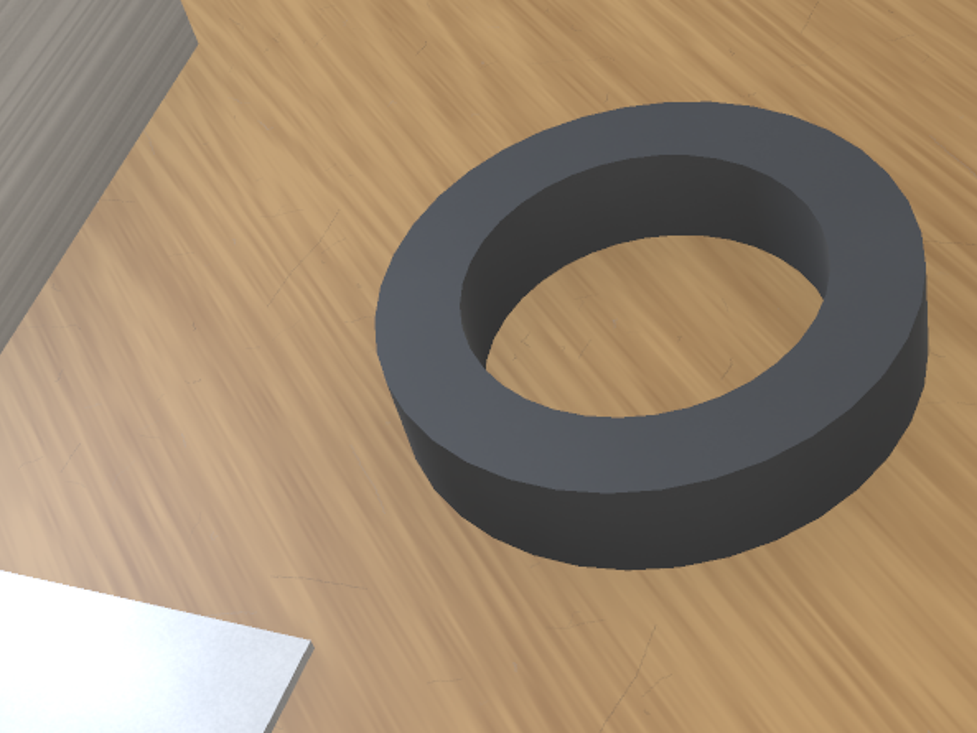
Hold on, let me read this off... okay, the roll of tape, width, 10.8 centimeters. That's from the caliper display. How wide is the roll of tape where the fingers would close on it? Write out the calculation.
Physical size ≈ 10.8 cm (given)
So the width is 10.8 cm.
